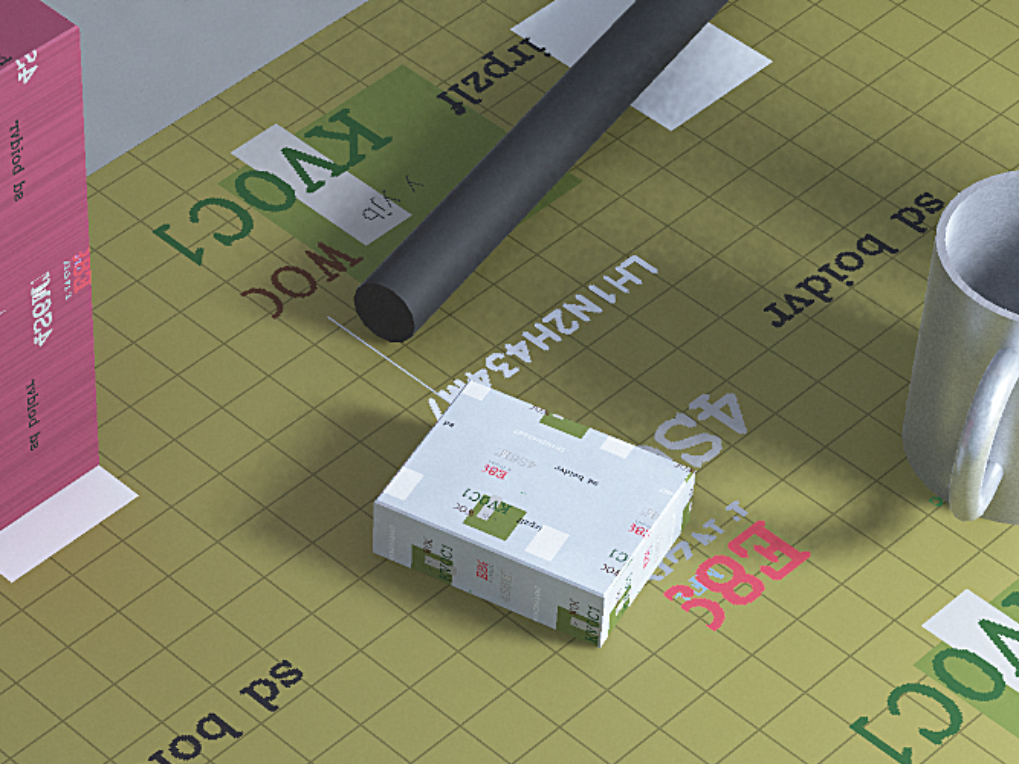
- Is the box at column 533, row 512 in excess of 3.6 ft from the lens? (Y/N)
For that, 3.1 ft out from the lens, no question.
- N.
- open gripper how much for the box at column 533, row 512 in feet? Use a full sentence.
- In reality, the box at column 533, row 512 is 0.2 ft wide.
